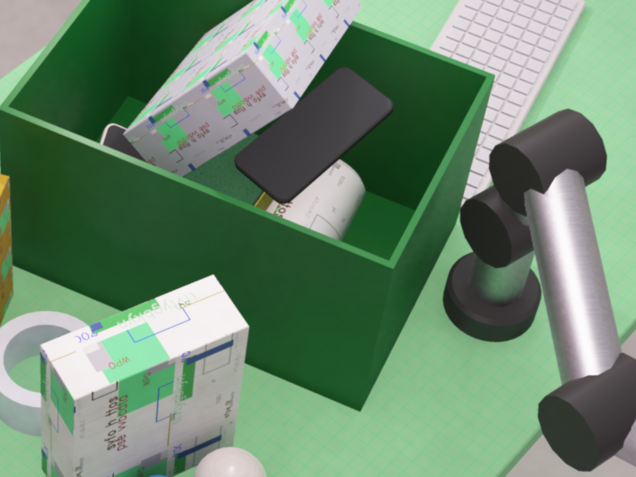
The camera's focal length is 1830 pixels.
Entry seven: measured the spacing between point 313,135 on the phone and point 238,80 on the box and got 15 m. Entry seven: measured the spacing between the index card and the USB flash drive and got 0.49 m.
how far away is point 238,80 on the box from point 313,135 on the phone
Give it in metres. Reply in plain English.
It looks closer to 0.15 m, so I'd double-check that 15 m.
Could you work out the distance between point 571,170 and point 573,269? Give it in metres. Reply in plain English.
They're about 0.1 m apart.
